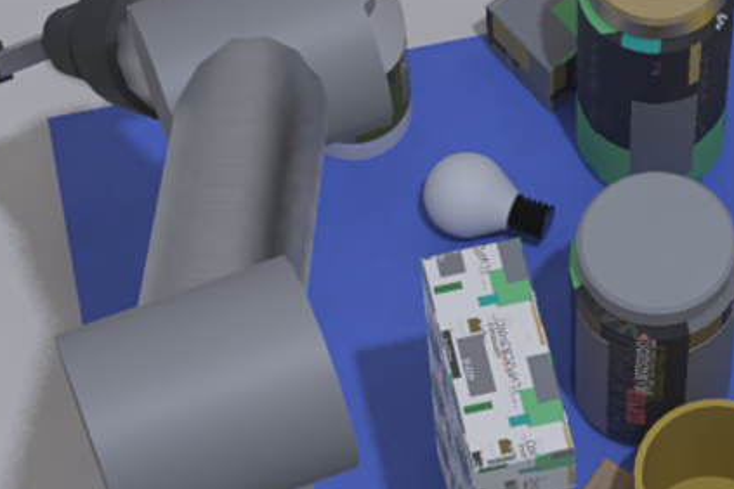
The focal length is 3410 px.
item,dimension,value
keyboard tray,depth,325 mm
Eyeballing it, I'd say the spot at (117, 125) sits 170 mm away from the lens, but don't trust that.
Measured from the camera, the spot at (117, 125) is 1551 mm away.
